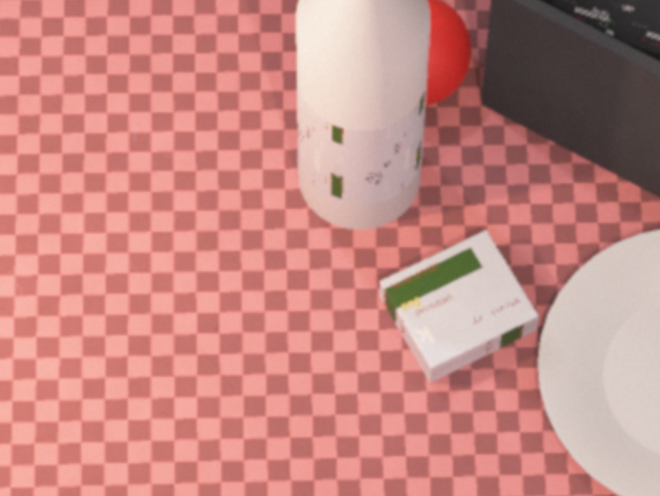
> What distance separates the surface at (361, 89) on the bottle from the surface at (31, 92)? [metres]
0.34
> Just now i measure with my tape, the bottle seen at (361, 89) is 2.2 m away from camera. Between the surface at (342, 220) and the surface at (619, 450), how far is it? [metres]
0.26
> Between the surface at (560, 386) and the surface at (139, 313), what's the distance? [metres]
0.31
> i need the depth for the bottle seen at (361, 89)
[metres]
2.2
